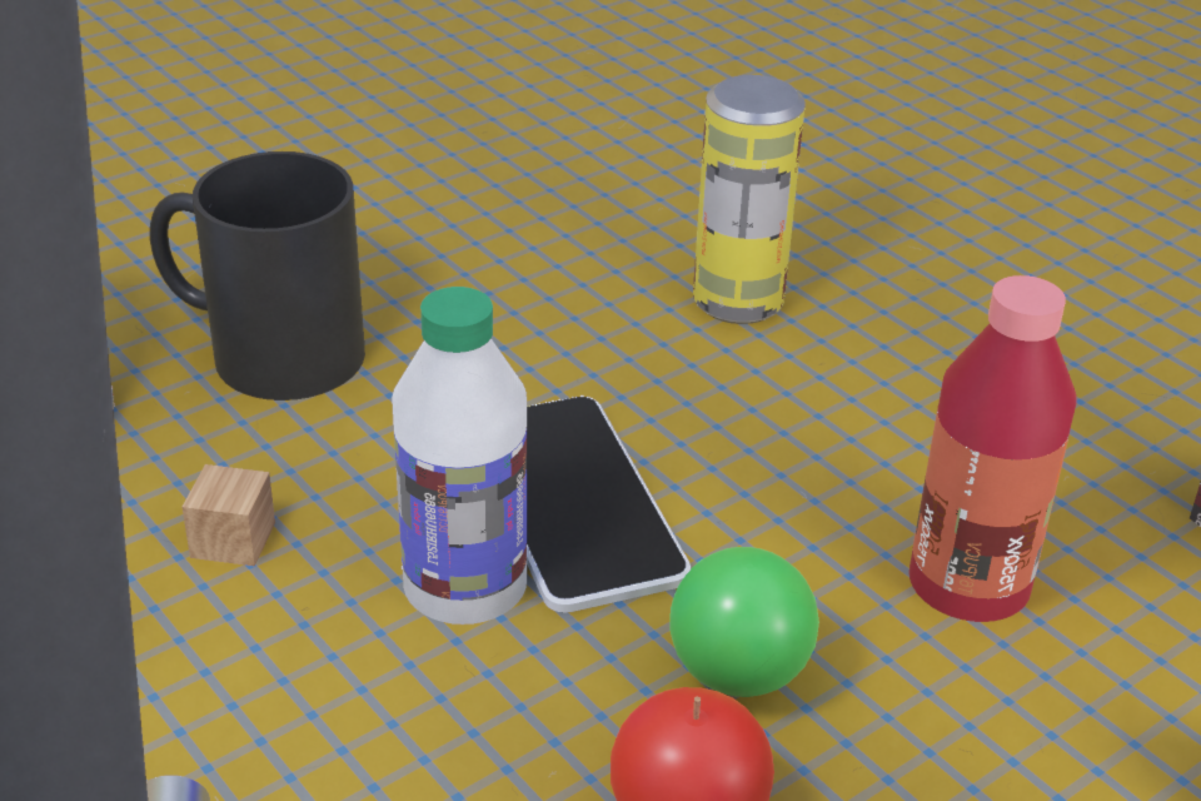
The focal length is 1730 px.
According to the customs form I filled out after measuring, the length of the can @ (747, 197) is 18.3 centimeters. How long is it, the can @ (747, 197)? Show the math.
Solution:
True size = 18.3 cm, as given
So the length is 18.3 cm.
